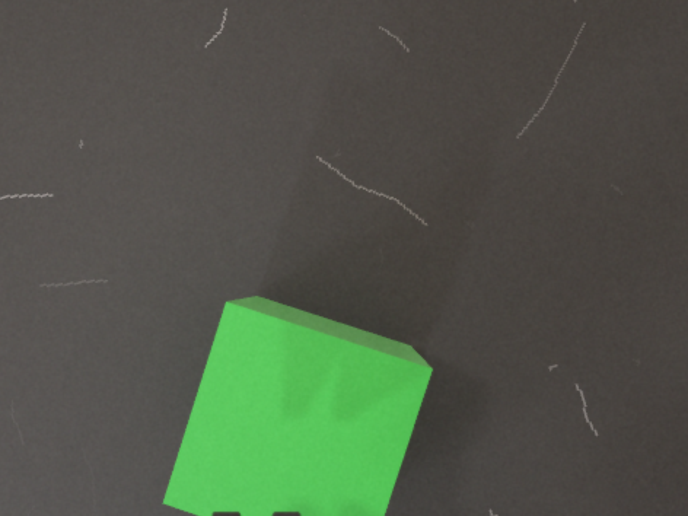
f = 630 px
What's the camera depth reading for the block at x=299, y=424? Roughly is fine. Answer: Close to 0.15 metres.
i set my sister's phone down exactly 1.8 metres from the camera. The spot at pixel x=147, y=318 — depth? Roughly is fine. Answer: About 0.2 metres from the camera.
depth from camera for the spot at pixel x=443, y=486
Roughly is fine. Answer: The spot at pixel x=443, y=486 sits about 0.2 metres away.
